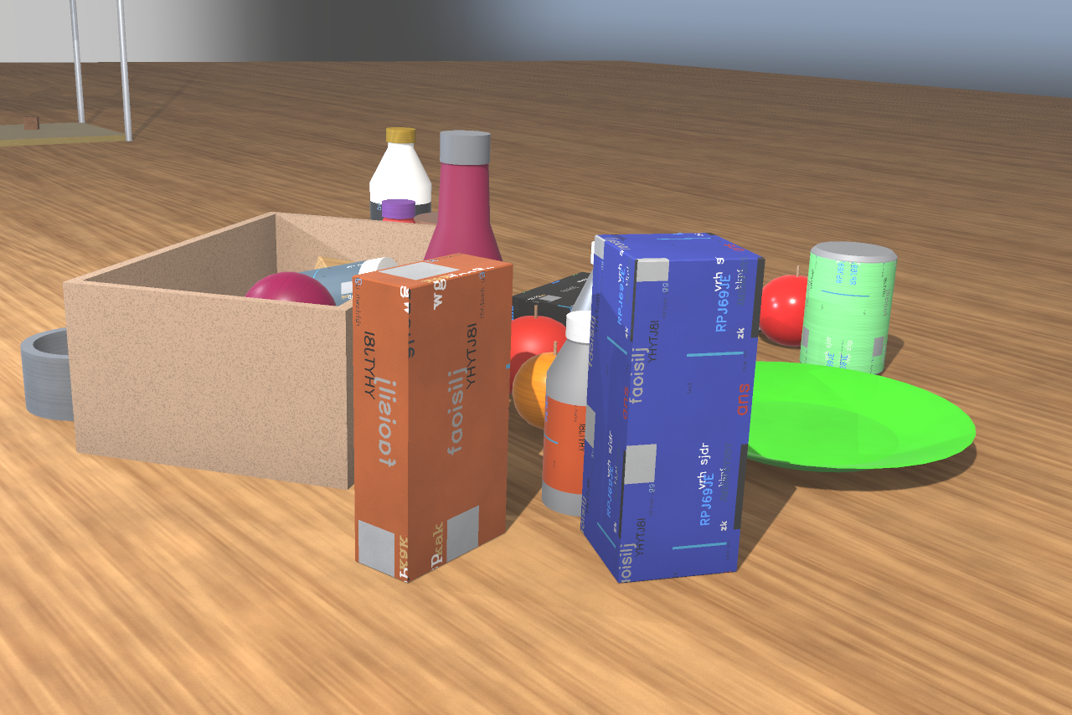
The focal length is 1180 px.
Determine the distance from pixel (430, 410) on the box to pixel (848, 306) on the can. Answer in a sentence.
They're about 50.8 centimeters apart.
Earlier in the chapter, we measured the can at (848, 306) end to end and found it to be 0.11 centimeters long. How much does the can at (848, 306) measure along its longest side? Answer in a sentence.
That 0.11 centimeters doesn't fit this picture. I'd estimate 11 centimeters.
